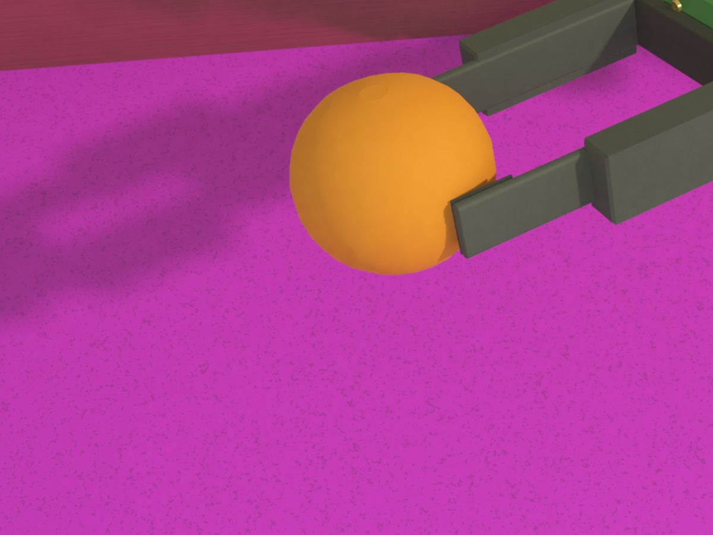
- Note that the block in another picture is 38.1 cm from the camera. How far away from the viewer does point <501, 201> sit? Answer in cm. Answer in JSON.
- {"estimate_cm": 42.5}
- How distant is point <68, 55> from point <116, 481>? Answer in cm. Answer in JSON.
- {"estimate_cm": 26.8}
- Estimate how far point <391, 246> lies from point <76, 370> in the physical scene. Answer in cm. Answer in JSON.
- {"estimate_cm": 31.3}
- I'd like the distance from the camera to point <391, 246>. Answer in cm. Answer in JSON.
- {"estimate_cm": 42.8}
